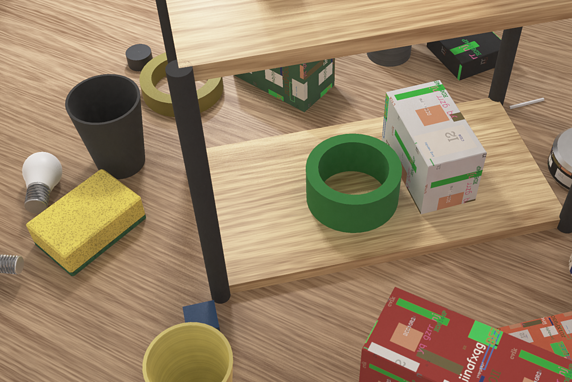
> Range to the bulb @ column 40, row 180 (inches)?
33.2 inches.
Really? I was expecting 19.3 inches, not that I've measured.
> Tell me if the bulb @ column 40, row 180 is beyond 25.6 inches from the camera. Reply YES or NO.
YES
